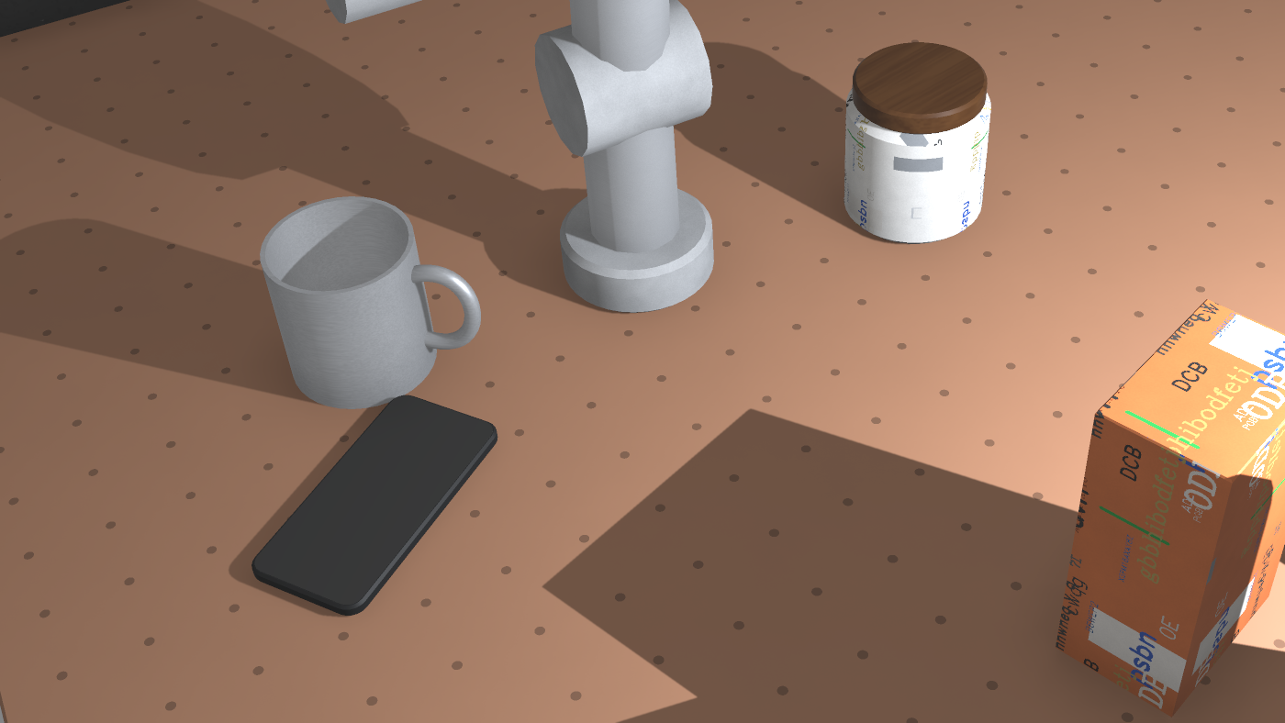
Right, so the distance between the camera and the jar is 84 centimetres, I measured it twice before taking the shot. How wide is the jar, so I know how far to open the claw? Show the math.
Depth ≈ 84.0 cm (from the question)
Opposite edges: (846, 140), (987, 145)
Apparent span = sqrt((987 - 846)^2 + (145 - 140)^2) = 141 px
Focal length ≈ 1690 px
True span = depth * apparent span / focal length = 84.0 * 141 / 1690 = 7.0 cm
